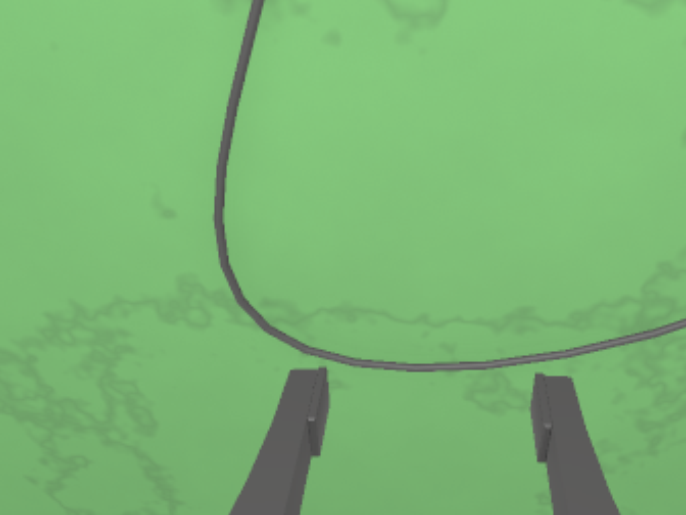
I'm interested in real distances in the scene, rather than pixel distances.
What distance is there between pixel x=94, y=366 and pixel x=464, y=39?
0.2 meters
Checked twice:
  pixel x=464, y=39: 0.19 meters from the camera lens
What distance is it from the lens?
0.19 meters
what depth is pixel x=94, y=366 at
0.3 meters
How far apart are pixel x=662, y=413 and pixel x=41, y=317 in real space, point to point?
0.26 meters
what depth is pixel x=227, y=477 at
0.34 meters
